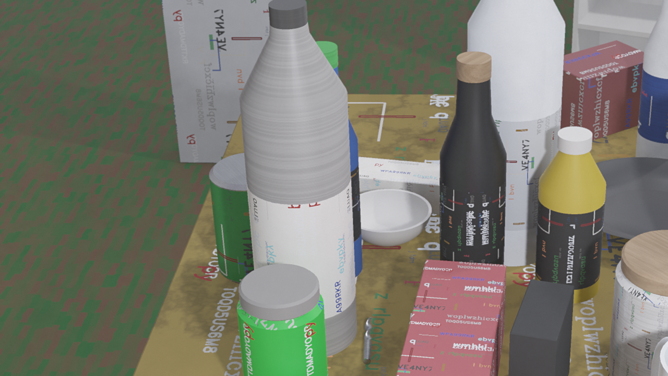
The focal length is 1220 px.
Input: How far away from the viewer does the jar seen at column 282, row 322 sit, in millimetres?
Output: 944
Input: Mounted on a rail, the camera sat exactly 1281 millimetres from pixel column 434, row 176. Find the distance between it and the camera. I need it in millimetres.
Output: 1281
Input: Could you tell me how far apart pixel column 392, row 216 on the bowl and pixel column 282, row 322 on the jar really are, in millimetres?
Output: 347
